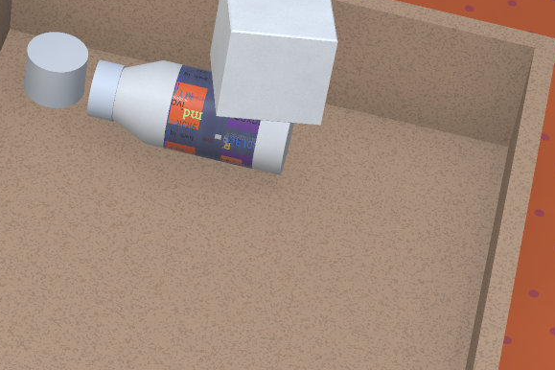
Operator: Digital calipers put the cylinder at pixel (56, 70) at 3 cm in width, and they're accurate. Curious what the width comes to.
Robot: 3 cm.
